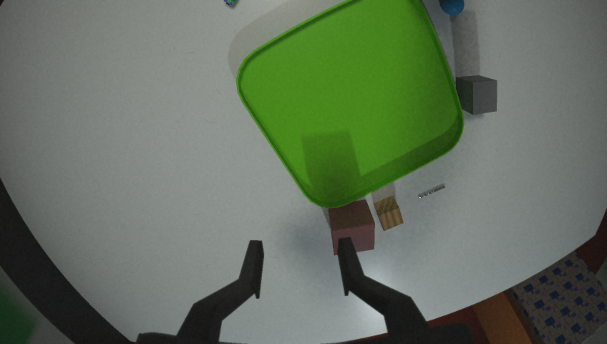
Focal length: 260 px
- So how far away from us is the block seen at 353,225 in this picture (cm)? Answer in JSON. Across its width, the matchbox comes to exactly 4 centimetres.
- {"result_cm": 36}
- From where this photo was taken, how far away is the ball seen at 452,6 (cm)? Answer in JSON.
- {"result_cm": 24}
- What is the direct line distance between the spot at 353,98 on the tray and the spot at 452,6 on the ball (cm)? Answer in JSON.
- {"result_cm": 19}
